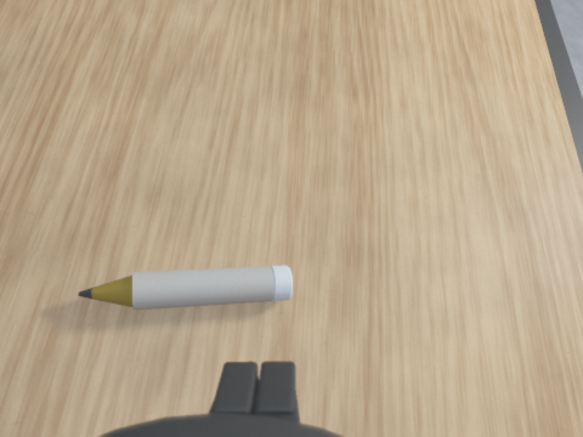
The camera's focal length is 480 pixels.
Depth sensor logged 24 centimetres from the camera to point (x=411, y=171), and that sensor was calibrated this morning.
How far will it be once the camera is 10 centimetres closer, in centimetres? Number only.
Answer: 14
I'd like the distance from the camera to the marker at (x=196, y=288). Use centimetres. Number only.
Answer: 17.3
